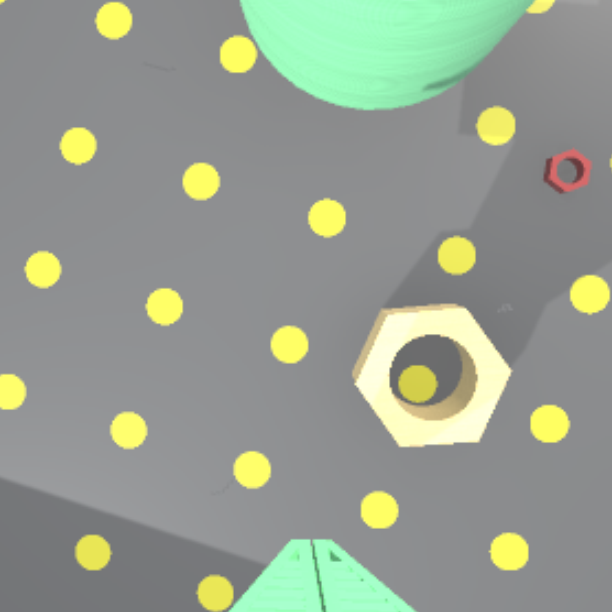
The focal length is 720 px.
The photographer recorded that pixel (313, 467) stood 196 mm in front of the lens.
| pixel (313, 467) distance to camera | 196 mm |
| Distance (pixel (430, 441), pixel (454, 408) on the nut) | 11 mm |
